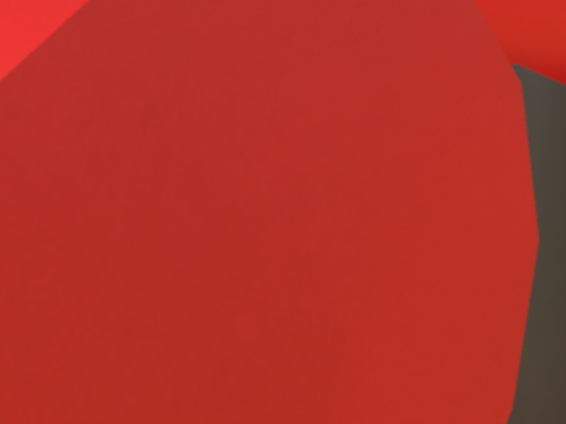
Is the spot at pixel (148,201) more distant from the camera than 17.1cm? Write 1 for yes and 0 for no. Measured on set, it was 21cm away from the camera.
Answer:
1
